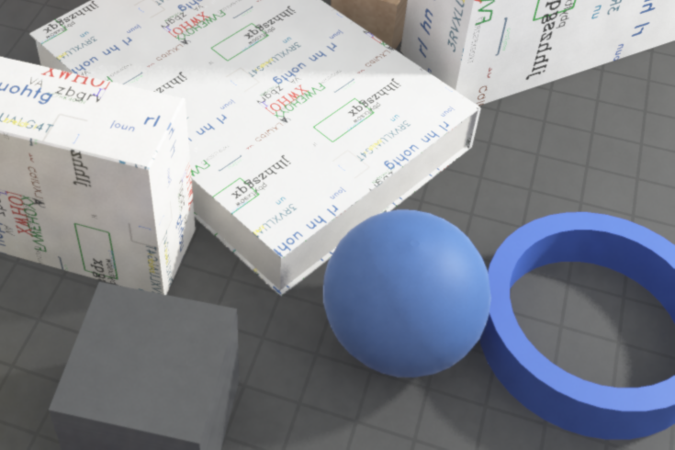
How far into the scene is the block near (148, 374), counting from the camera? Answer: 360 mm
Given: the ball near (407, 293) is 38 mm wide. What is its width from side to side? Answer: 38 mm
